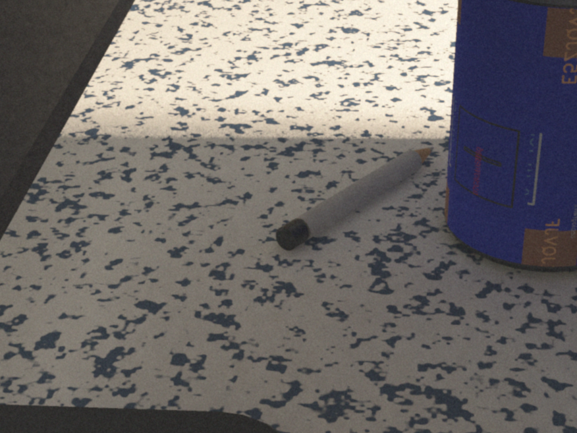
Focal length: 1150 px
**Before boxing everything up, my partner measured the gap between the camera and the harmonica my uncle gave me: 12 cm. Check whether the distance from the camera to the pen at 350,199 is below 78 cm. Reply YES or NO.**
YES.

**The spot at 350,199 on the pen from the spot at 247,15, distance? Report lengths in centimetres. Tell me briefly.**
Roughly 25 cm.

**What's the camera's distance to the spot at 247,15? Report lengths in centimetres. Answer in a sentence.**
The depth is 69 cm.

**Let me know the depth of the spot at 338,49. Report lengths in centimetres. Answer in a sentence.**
The spot at 338,49 sits about 64 cm away.

